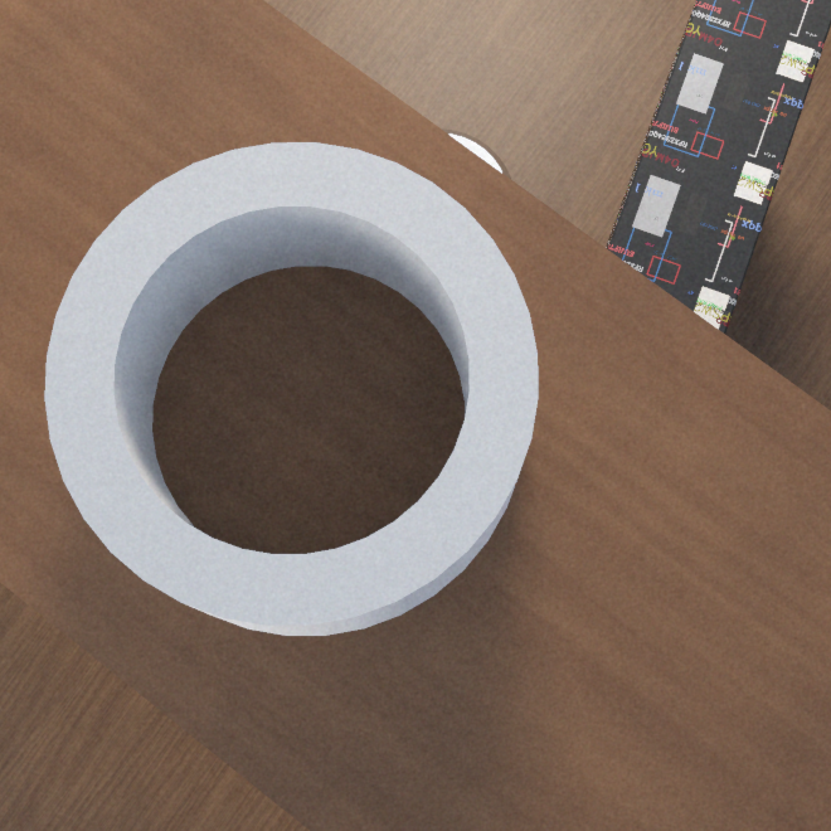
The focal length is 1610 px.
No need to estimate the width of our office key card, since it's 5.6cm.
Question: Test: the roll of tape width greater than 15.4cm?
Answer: No

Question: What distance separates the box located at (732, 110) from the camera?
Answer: 62.8cm

